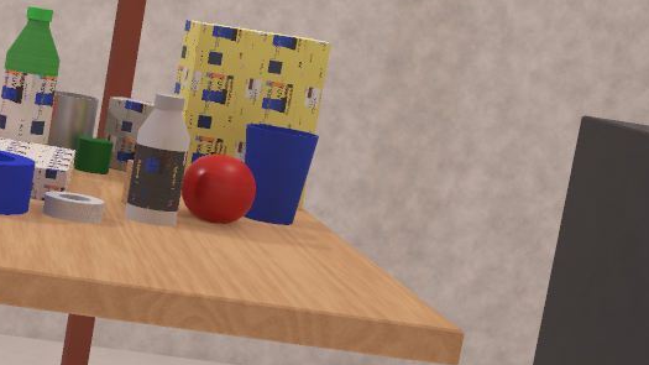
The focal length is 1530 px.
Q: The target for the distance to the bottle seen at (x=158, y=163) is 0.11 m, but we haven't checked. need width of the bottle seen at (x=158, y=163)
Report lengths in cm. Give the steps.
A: Distance ≈ 153.1 cm
Edge pixels: (135, 155), (184, 163)
Apparent span = √((184 − 135)² + (163 − 155)²) = 50 px
Actual span = distance × apparent span ÷ focal length = 153.1 × 50 ÷ 1530 = 5.0 cm
